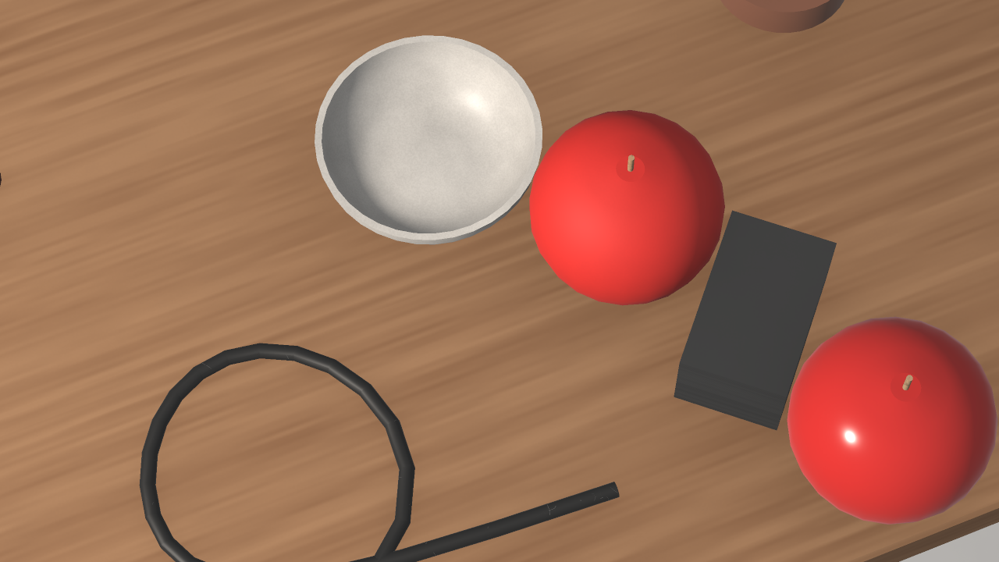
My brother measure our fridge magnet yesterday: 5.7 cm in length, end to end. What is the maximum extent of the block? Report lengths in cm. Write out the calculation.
Depth: about 99.7 cm
Edges: (723, 412), (783, 226)
Size in pixels = sqrt((783 - 723)^2 + (412 - 226)^2) = 195 px
Focal length: about 2400 px
True size = depth * size in pixels / focal length = 99.7 * 195 / 2400 = 8.1 cm
